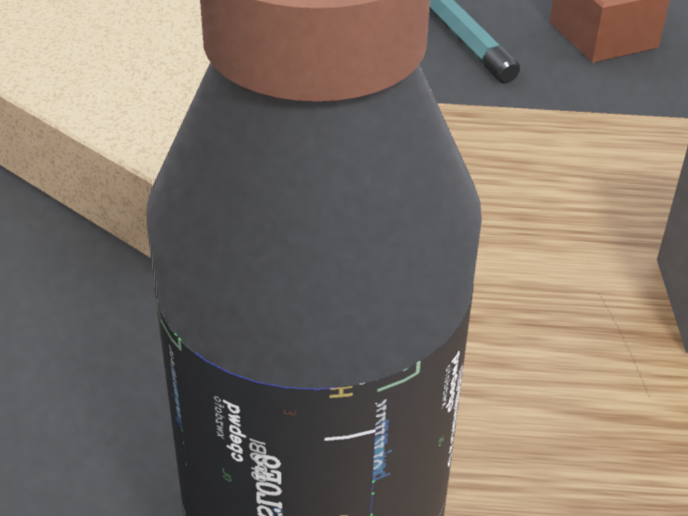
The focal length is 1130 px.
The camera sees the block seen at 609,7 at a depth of 0.37 m.
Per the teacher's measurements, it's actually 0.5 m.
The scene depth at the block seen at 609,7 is 0.5 m.
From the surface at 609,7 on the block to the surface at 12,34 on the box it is 0.254 m.
